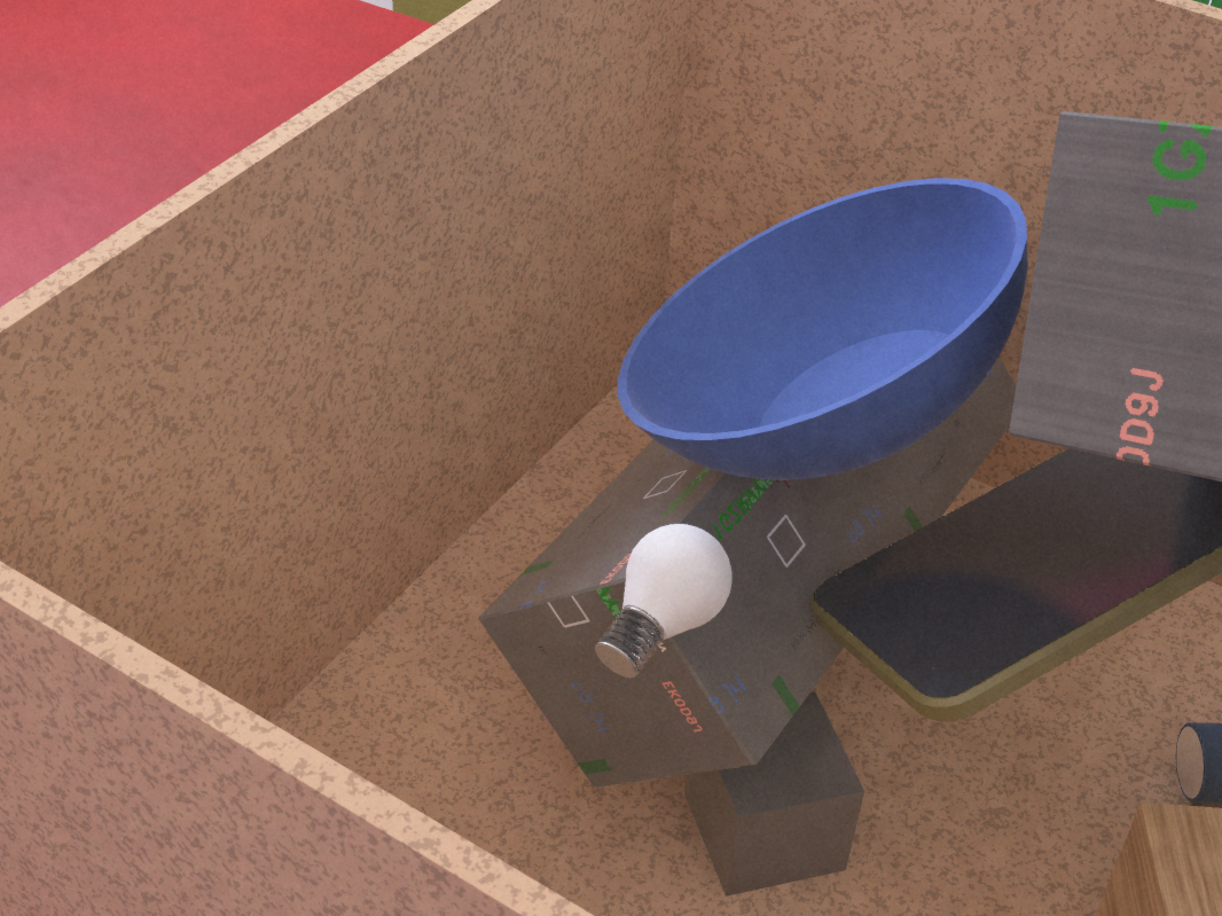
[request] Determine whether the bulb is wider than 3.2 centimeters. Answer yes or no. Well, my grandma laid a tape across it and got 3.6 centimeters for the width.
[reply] Yes
